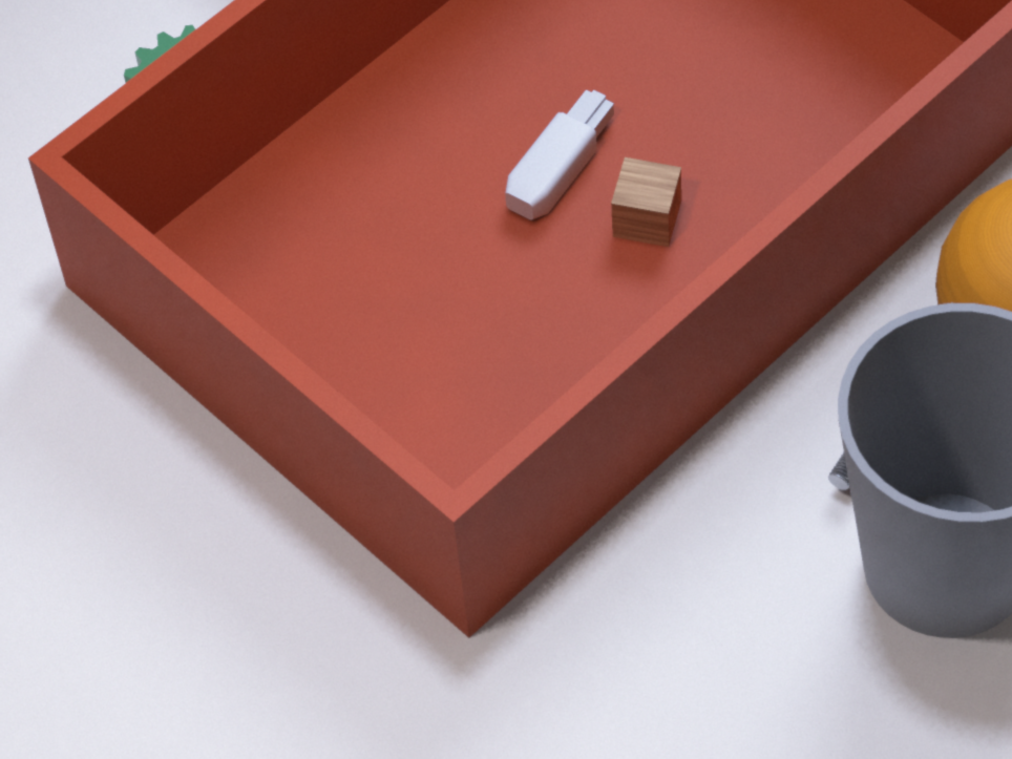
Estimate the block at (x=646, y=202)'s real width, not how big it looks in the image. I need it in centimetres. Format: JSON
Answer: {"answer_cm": 2.3}
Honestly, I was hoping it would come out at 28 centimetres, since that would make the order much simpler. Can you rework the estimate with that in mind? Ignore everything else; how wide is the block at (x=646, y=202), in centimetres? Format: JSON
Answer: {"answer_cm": 2.3}
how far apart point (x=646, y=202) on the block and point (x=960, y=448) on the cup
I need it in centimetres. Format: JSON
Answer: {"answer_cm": 14.4}
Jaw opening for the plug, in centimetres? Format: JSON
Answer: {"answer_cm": 1.8}
